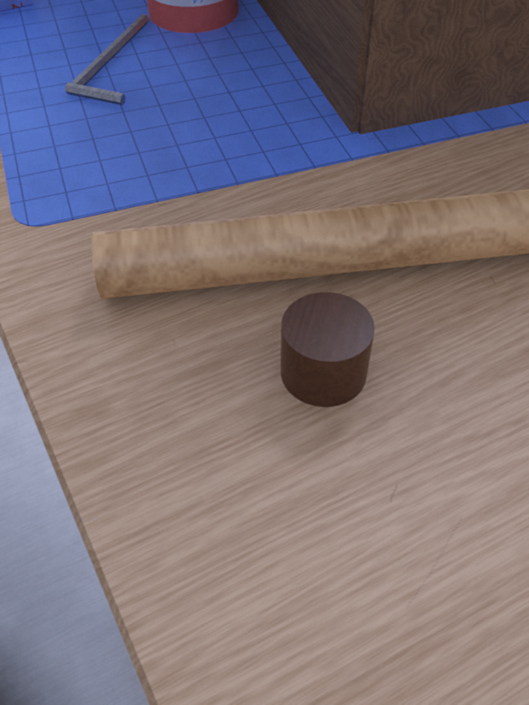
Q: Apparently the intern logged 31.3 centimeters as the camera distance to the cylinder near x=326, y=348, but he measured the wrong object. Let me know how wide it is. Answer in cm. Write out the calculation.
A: Distance ≈ 22.7 cm
Opposite edges: (281, 348), (371, 350)
Size in pixels = √((371 - 281)² + (350 - 348)²) = 90 px
Focal length ≈ 710 px
Actual size = distance · size in pixels / focal length = 22.7 · 90 / 710 = 2.9 cm
